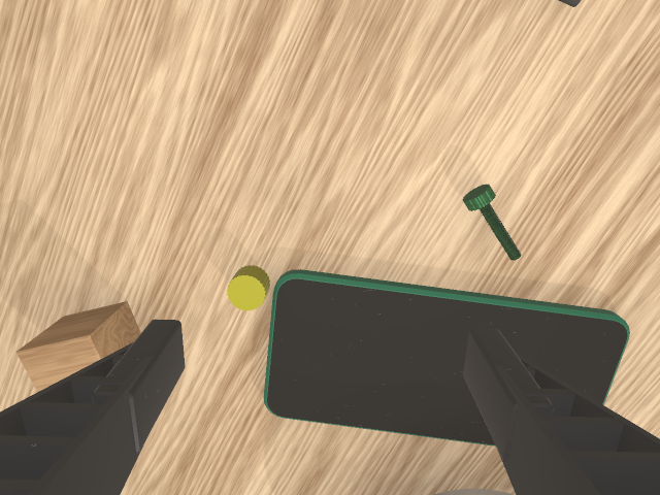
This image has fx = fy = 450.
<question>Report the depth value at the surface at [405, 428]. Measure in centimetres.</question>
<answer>I'd say 21.6 cm.</answer>
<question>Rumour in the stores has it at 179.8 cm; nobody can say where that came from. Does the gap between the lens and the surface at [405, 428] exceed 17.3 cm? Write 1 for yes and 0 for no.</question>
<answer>1</answer>
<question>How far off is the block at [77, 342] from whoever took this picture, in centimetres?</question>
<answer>It's roughly 18 cm from the lens.</answer>
